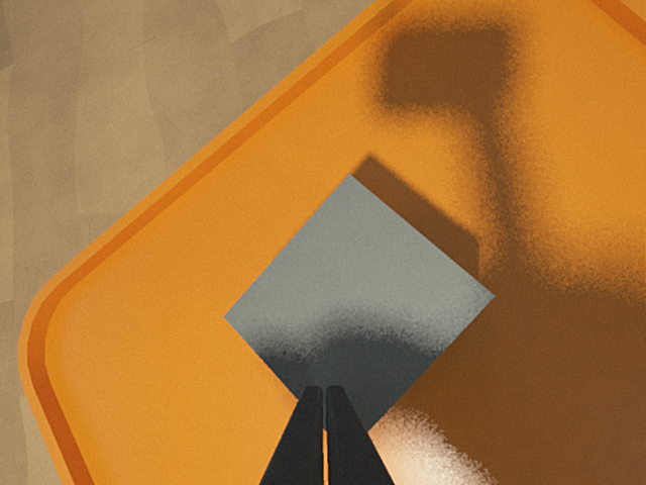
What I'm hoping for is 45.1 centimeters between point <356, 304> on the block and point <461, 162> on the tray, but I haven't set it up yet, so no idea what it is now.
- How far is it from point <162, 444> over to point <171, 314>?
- 5.8 centimeters.
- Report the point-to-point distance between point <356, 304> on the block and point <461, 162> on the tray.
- 9.3 centimeters.
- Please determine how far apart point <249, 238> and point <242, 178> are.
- 3 centimeters.
